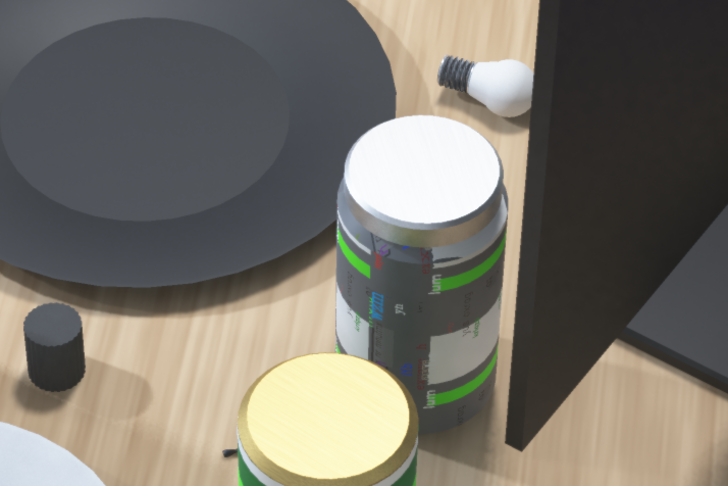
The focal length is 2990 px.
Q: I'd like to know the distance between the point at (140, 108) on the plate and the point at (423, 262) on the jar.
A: 0.27 m
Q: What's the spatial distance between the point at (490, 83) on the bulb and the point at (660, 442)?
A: 0.22 m
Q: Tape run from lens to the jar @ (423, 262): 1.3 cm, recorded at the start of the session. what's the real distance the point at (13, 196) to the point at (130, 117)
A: 0.08 m
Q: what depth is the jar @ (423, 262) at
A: Roughly 1.26 m. The 1.3 cm figure must have the wrong number or unit.
